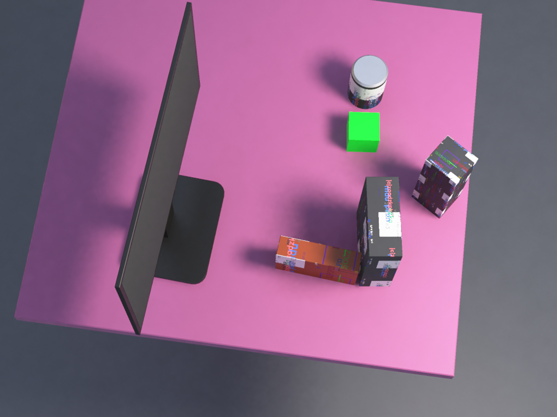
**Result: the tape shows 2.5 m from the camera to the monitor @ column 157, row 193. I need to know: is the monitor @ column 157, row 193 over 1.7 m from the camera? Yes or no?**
yes

